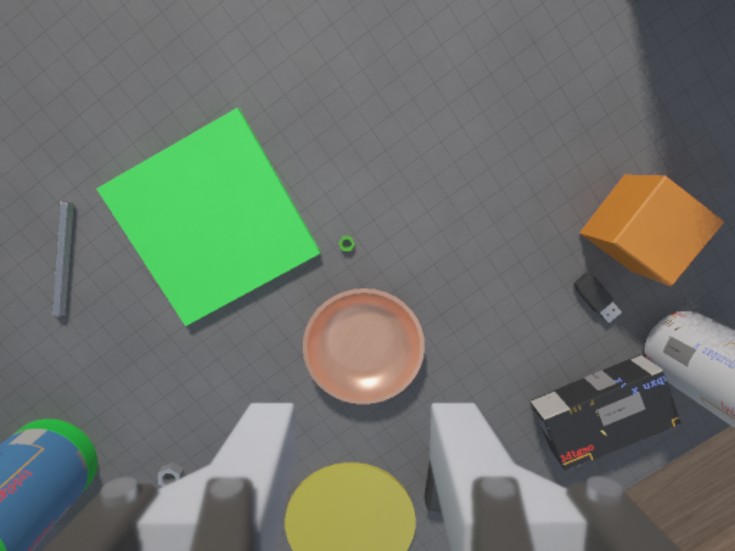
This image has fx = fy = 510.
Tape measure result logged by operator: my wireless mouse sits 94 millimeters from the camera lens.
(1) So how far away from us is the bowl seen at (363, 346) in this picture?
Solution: 366 millimeters
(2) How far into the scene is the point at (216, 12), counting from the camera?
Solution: 321 millimeters
